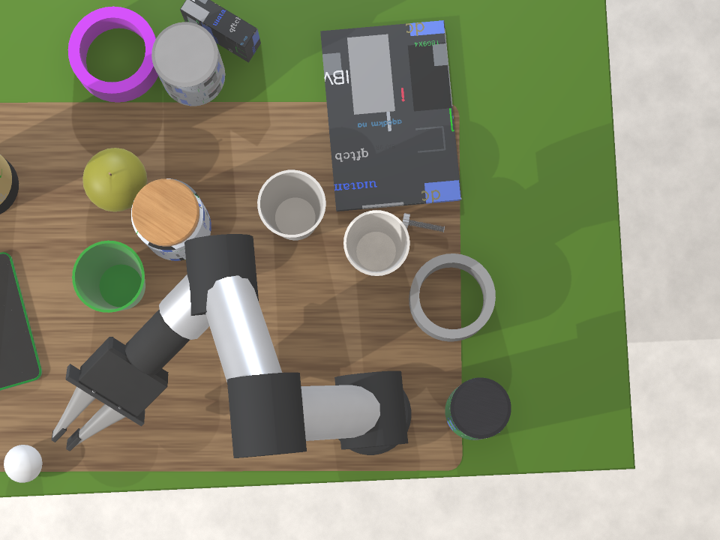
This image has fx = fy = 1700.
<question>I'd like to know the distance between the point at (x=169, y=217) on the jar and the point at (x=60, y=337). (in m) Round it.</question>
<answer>Around 0.2 m.</answer>
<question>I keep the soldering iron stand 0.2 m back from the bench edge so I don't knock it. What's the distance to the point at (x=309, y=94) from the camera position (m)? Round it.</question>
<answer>Roughly 2 m from the viewpoint.</answer>
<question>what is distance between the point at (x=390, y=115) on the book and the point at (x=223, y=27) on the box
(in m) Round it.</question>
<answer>They're about 0.2 m apart.</answer>
